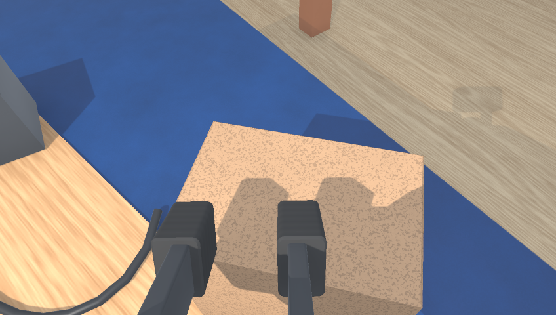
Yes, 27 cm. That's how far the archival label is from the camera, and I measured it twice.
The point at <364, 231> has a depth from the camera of 12 cm.
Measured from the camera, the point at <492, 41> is 158.5 cm away.
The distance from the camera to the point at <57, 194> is 24.7 cm.
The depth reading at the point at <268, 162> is 13.8 cm.
